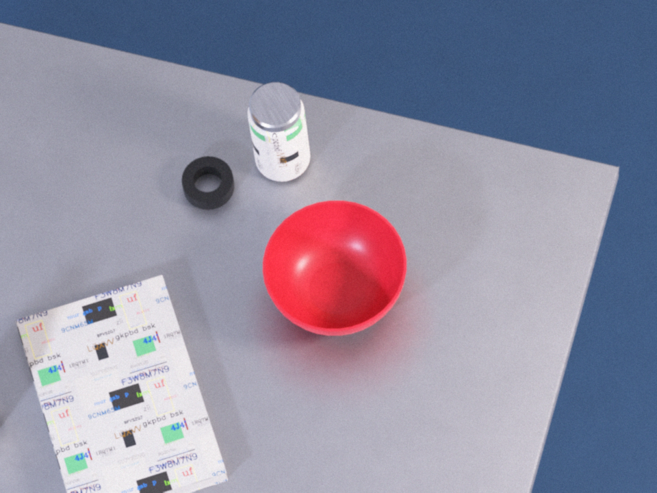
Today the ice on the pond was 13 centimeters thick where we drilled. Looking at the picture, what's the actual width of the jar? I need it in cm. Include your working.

Distance ≈ 336.9 cm
Opposite edges: (251, 136), (305, 127)
Size in pixels = sqrt((305 - 251)^2 + (136 - 127)^2) = 55 px
Focal length ≈ 3070 px
True size = distance * size in pixels / focal length = 336.9 * 55 / 3070 = 6.0 cm
